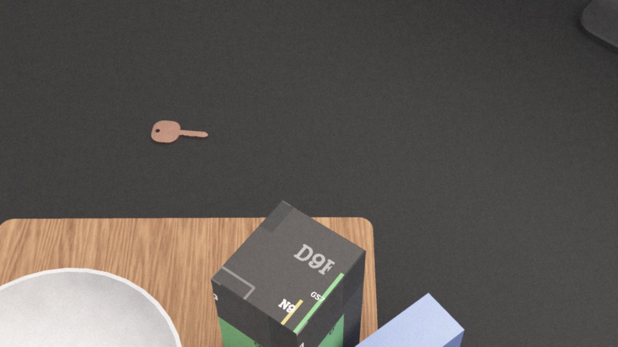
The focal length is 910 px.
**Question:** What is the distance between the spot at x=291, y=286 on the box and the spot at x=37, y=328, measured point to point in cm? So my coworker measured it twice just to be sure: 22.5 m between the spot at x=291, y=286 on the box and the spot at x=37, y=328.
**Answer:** I think there's been a mix-up: it looks like 22.5 cm, not 22.5 m.

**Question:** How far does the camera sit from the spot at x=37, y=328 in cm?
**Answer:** 65.8 cm from the camera.

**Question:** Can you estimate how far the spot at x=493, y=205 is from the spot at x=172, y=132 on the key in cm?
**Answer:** Roughly 27.7 cm.

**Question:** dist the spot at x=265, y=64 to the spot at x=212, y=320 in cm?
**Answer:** About 26.3 cm.

